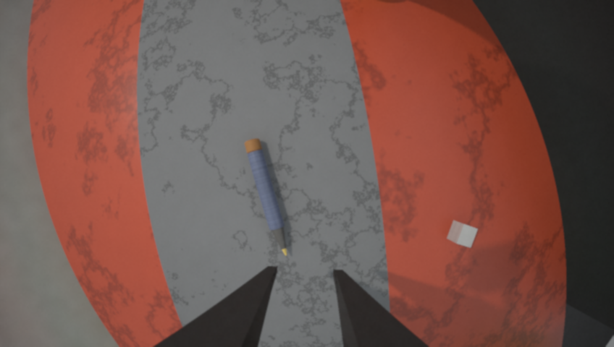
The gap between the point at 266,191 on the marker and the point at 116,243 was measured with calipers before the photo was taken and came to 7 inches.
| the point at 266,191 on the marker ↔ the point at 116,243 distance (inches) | 7 |
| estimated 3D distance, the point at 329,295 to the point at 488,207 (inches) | 7 |
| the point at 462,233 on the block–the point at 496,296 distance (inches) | 5 |
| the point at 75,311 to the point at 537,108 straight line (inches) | 34 |
